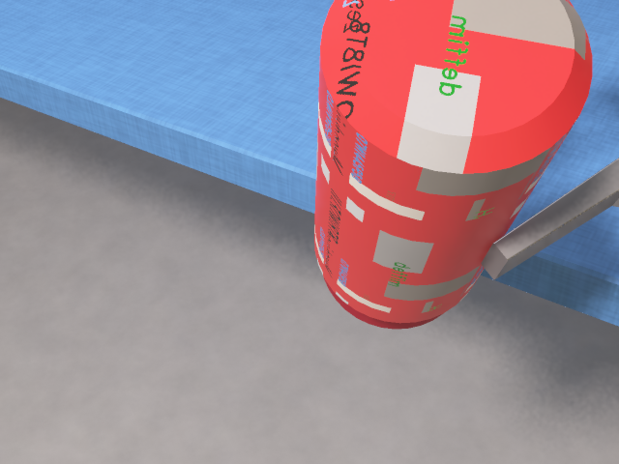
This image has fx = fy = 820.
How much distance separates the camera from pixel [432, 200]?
19.4 centimeters, roughly.
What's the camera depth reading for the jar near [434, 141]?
Maybe 17.7 centimeters.
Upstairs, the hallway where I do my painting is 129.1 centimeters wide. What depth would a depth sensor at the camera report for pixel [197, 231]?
It's roughly 148.2 centimeters from the lens.
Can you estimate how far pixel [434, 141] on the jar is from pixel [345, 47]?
Looks like 3 centimeters.
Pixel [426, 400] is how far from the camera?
Somewhere near 118 centimeters.
